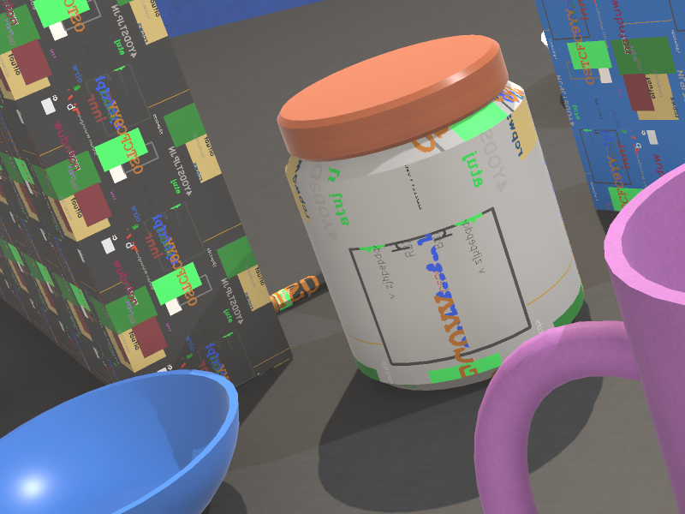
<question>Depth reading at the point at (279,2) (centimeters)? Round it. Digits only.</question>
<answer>431</answer>
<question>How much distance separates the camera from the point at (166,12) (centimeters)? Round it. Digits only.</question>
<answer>407</answer>
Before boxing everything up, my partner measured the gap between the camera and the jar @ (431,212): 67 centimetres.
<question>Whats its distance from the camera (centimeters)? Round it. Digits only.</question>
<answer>67</answer>
